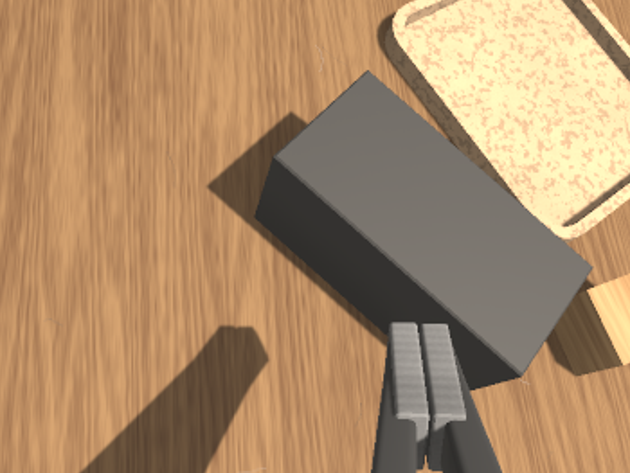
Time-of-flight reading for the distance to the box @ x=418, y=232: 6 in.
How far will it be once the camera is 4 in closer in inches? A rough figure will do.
2 in
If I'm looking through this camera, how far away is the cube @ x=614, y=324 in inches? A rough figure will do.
7 in
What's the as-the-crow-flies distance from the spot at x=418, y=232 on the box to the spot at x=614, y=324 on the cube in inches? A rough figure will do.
3 in
